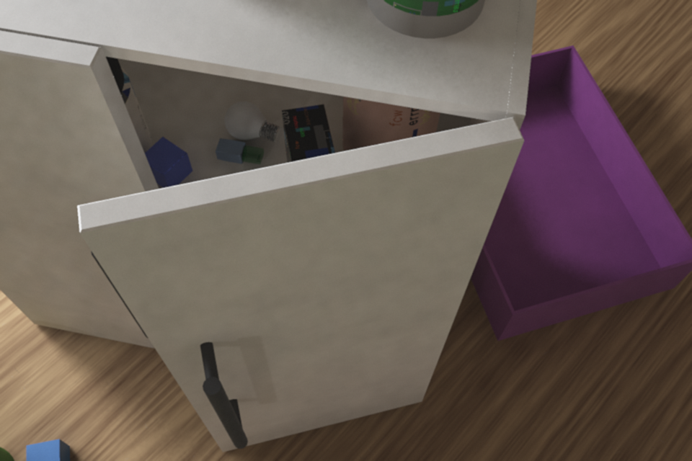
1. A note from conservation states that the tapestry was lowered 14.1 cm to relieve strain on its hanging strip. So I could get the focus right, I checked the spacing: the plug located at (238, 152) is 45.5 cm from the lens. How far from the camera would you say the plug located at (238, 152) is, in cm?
That's given as 45.5 centimetres.
